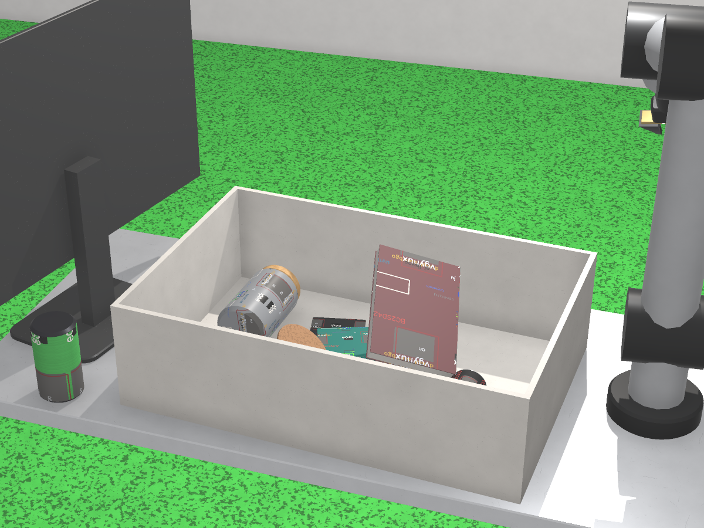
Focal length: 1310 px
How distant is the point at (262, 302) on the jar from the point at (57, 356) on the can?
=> about 0.32 m
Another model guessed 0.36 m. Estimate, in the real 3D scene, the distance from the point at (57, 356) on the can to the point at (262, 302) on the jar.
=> about 0.32 m
